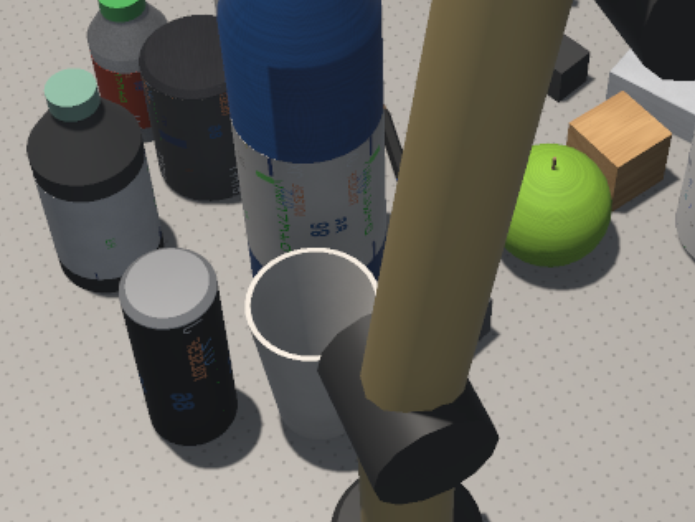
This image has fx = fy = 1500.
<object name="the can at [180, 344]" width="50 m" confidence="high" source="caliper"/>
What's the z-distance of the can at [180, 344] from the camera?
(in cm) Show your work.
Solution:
50 m can't be right, so I'll go by the picture.
Actual size: about 5.0 cm
Opposite edges: (135, 358), (225, 335)
Size in the image = sqrt((225 - 135)^2 + (358 - 335)^2) = 93 px
Depth = focal length * actual size / size in the image = 1500 * 5.0 / 93 = 80.6 cm
